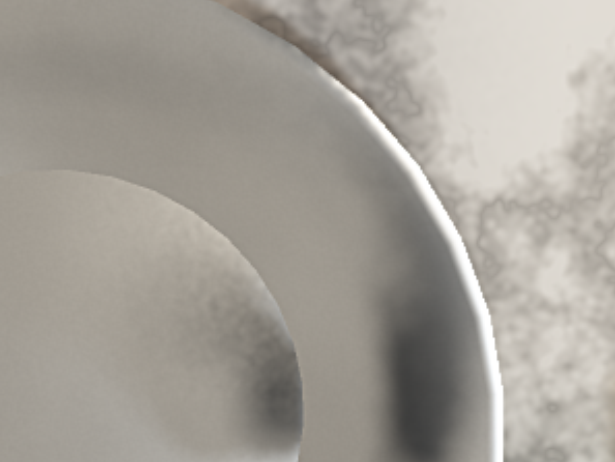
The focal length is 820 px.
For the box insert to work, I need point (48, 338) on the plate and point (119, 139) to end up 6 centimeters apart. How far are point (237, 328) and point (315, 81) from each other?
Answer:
5 centimeters
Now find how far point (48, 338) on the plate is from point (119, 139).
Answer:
4 centimeters
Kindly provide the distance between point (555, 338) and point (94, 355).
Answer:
9 centimeters
